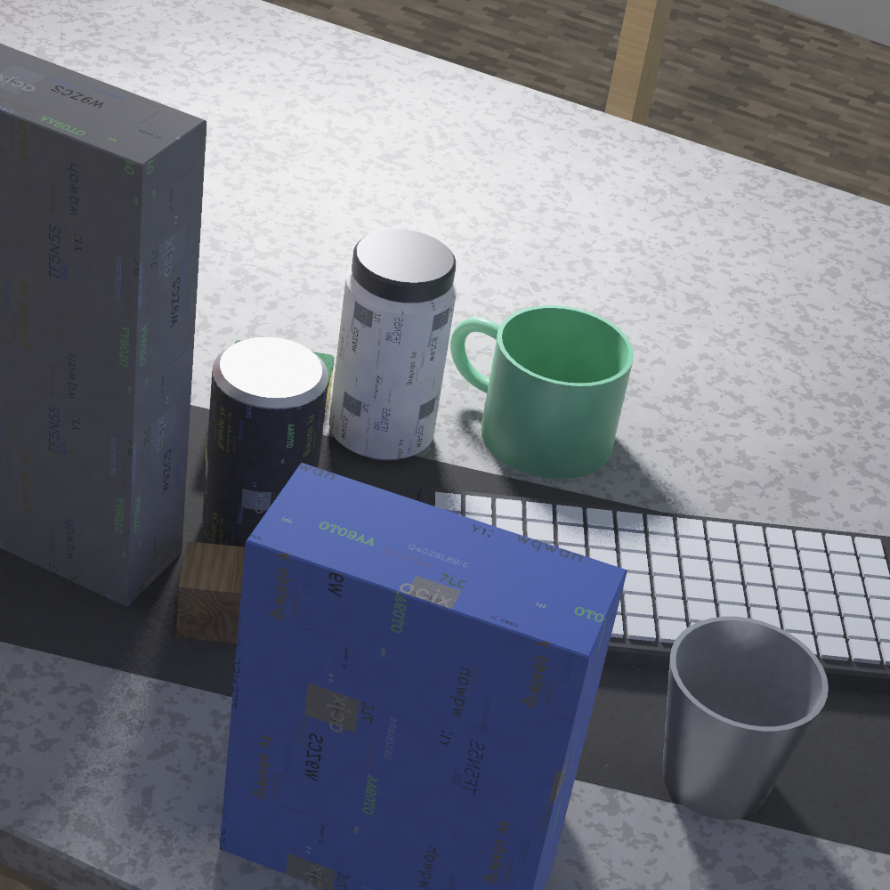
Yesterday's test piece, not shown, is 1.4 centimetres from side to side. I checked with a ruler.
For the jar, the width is 6.7 centimetres.
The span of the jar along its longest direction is 14.7 centimetres.
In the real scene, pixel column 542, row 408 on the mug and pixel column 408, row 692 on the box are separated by 38 centimetres, point to point.
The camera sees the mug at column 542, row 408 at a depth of 119.7 centimetres.
